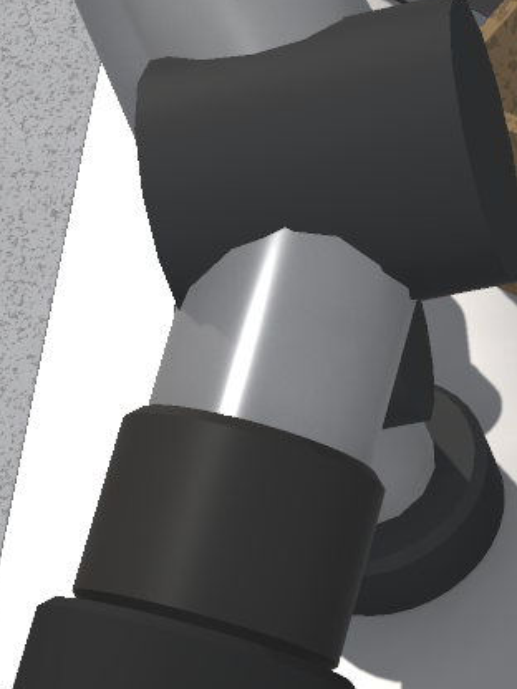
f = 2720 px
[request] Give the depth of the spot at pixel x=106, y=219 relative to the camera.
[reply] 1232mm
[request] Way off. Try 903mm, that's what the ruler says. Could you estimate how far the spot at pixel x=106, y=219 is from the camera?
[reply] 903mm
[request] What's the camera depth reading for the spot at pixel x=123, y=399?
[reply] 851mm
